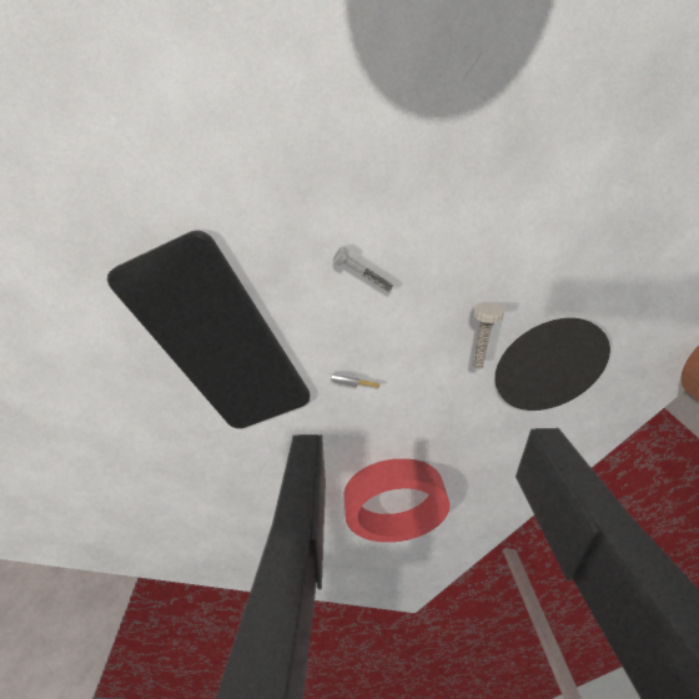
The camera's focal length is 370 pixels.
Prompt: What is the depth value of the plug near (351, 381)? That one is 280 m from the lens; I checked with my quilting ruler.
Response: Roughly 276 millimetres. The 280 m figure must have the wrong number or unit.

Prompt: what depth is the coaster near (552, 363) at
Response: 287 millimetres

